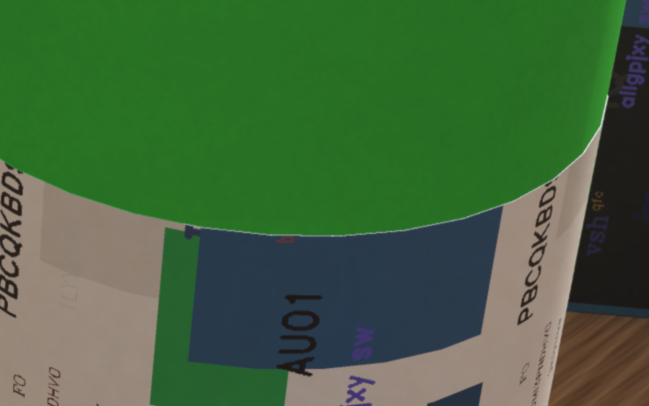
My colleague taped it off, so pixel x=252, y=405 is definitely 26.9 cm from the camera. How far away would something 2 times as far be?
It works out to 53.8 cm.
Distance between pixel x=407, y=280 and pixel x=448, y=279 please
It comes to 0.6 cm.
